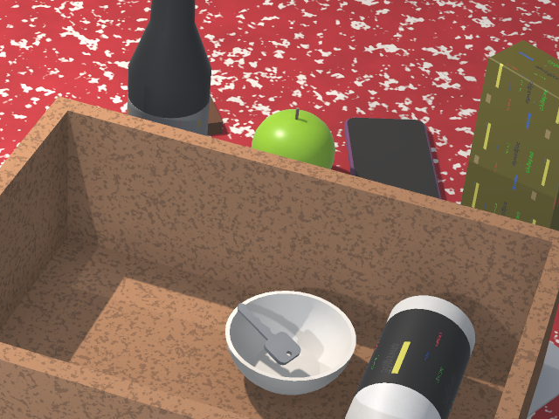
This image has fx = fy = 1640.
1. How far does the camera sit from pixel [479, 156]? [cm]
122.1 cm
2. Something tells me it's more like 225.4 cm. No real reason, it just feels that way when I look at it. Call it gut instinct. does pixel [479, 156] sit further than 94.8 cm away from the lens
yes
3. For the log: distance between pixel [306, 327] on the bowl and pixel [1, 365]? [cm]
26.6 cm
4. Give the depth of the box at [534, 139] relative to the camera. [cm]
117.2 cm
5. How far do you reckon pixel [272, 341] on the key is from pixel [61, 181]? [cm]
20.1 cm
